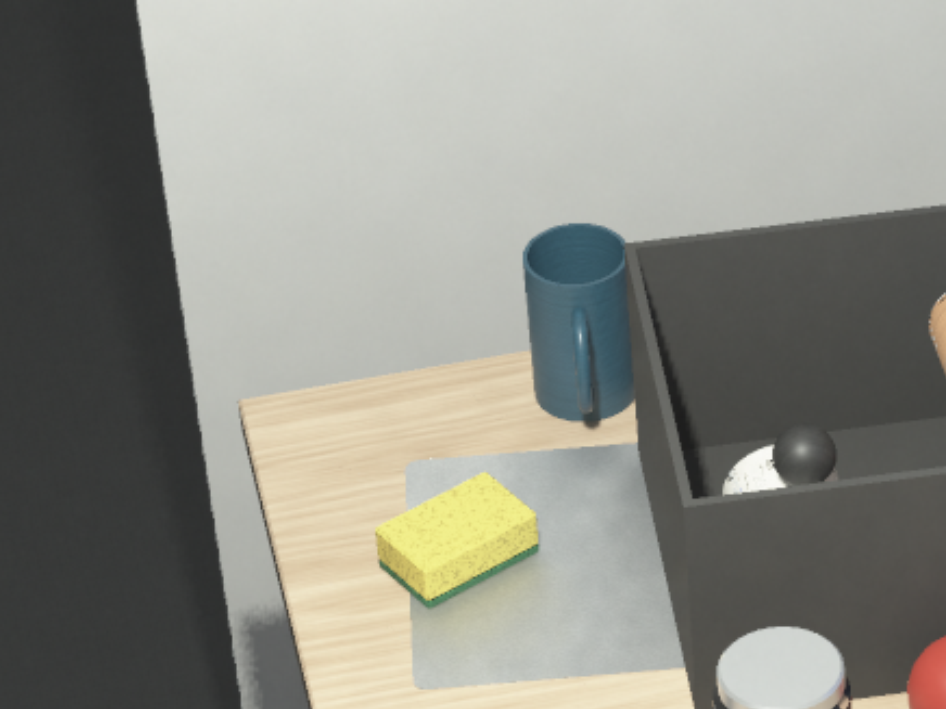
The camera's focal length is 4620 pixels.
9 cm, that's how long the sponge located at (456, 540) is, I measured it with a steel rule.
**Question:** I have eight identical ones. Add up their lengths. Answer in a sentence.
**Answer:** Going by the figure you gave, it's 72 cm.

